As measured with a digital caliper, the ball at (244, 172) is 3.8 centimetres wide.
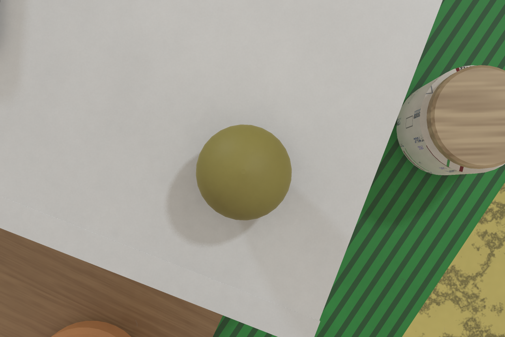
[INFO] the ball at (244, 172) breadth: 3.8 centimetres
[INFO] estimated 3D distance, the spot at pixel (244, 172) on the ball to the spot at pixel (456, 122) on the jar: 23.5 centimetres
